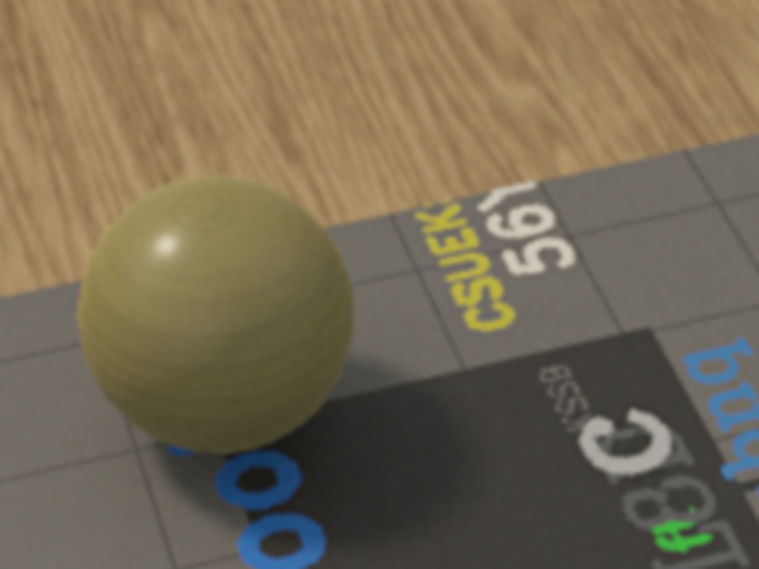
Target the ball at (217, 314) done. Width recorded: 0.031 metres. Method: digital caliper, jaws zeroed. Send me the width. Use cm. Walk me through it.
Physical span = 3.1 cm (as stated)
No estimate is needed, so the answer is 3.1 cm.
